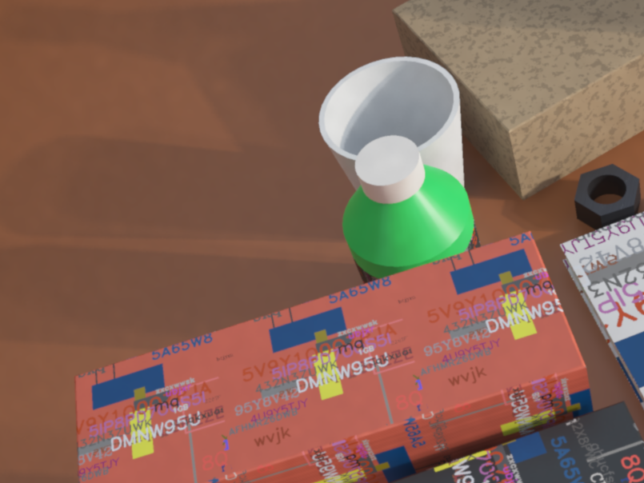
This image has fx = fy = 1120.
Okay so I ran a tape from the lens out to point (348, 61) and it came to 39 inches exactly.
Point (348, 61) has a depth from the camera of 39 inches.
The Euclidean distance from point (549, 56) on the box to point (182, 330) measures 14 inches.
